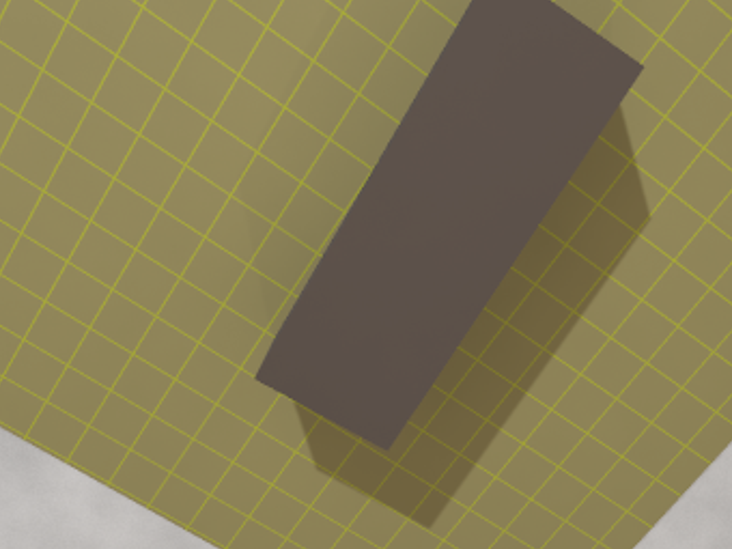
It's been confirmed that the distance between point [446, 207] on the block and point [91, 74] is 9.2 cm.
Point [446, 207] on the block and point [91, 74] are 9.2 cm apart.
